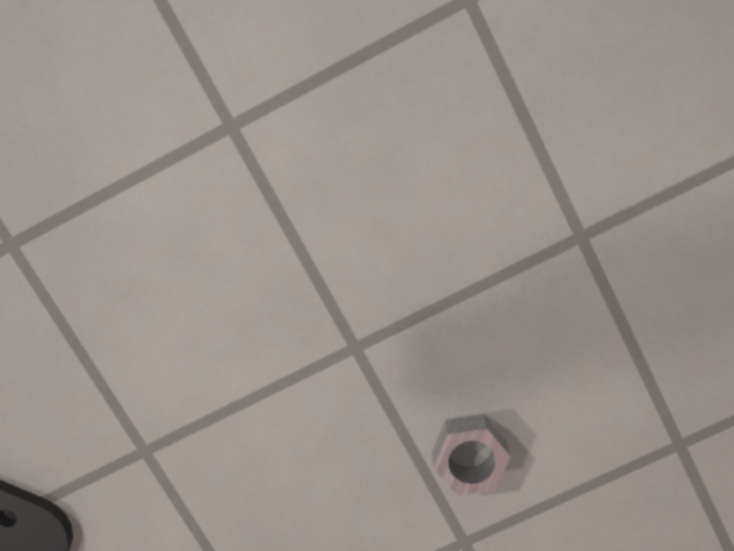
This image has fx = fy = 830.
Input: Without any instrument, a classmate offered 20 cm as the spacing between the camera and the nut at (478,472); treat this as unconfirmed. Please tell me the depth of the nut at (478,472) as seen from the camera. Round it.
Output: I'd say 16 cm.
